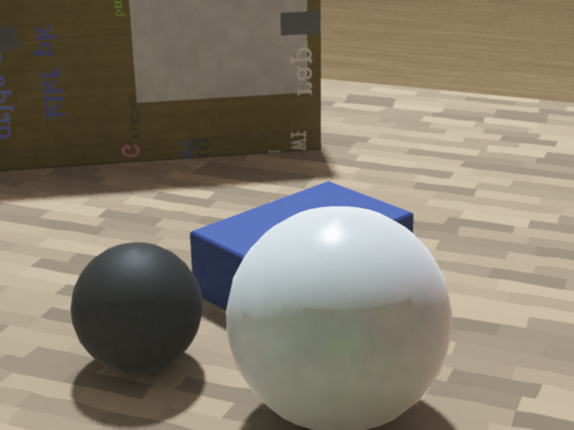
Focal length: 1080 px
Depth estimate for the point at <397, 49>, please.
142.8 in
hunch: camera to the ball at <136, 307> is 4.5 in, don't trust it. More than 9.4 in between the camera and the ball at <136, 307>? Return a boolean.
true
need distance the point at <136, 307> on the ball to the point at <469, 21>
148.8 in
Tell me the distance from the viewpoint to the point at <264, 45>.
20.6 in
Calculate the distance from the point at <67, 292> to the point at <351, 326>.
6.3 in
